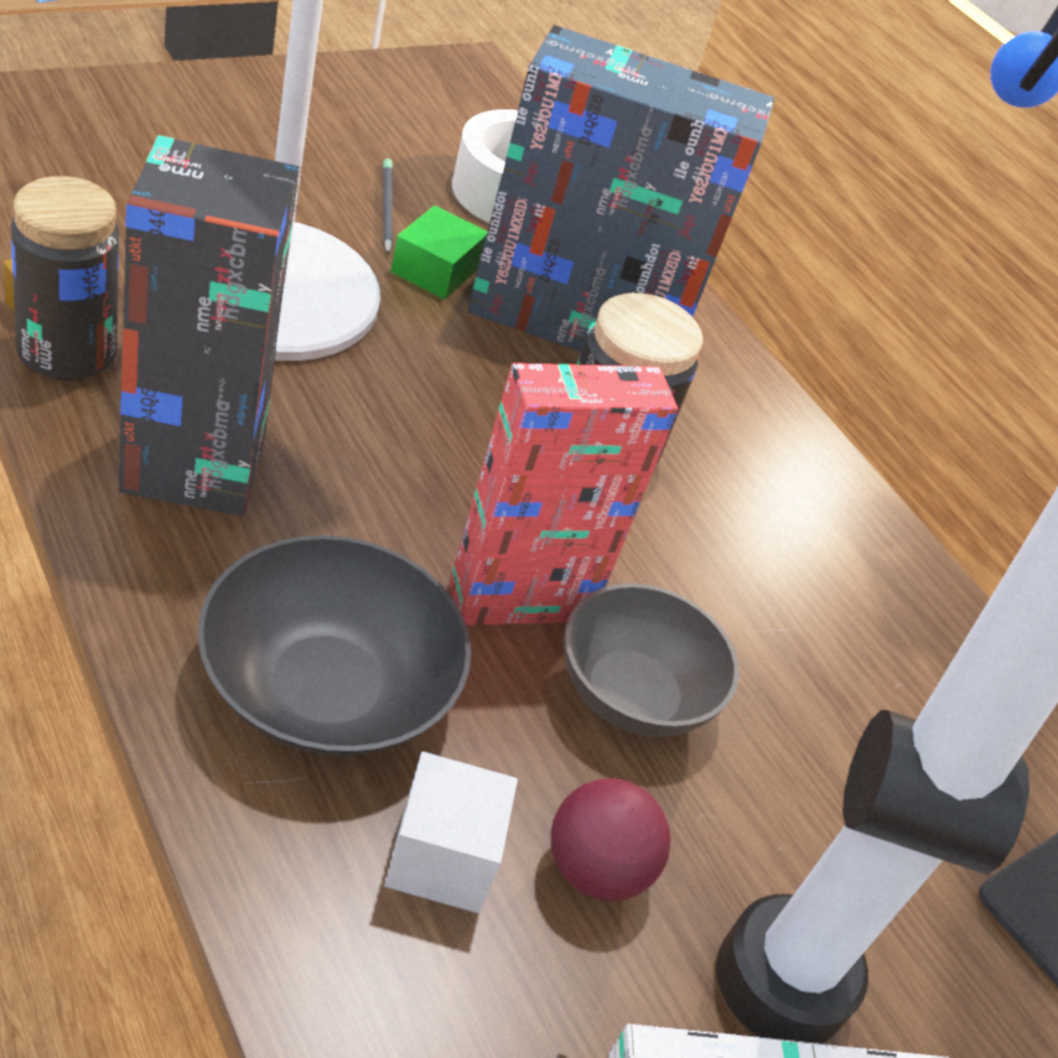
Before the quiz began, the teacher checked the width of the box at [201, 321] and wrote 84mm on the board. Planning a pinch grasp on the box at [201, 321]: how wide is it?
84mm.
